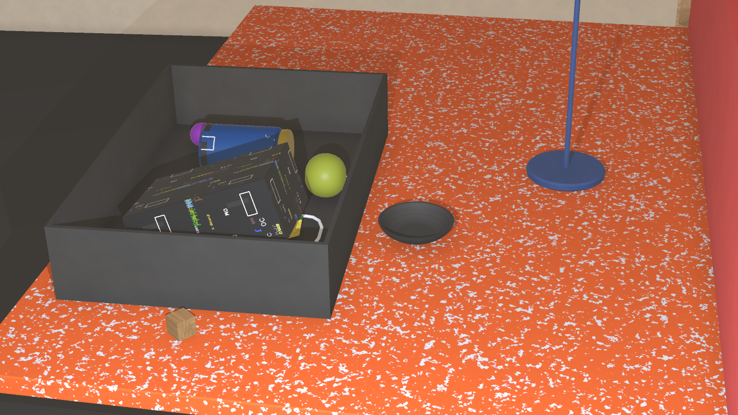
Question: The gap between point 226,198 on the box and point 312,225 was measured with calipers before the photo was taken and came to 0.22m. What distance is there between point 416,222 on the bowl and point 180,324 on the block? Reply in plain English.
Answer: I get 0.38m.

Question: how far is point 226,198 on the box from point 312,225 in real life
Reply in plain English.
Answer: The stated value is 0.22m.

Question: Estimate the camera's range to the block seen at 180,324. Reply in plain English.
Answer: The depth is 1.4m.

